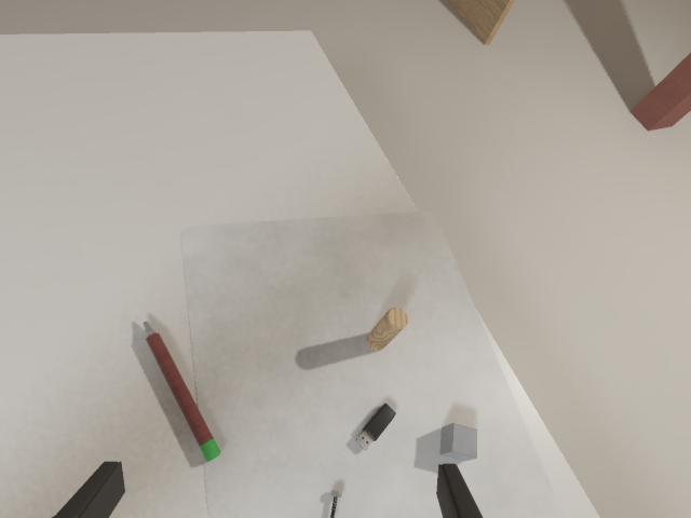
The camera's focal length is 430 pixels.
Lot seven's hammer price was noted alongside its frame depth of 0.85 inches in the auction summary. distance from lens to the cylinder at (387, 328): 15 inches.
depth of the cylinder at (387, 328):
15 inches.
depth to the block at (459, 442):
14.7 inches.
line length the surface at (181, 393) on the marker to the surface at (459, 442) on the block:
9.4 inches.
